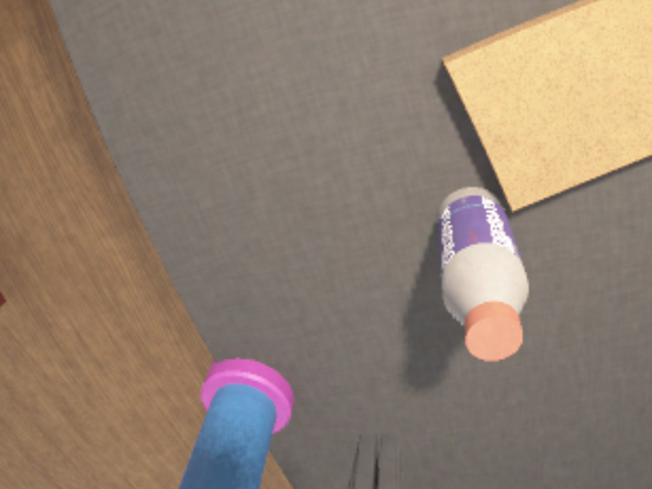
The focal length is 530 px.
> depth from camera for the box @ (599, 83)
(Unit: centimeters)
~28.9 cm
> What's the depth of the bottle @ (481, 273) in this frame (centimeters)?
~27.7 cm
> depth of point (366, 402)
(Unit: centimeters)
~48.6 cm
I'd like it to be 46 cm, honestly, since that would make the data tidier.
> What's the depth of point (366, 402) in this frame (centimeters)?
~48.6 cm
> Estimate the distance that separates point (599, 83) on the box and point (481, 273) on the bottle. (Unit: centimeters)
~14.6 cm
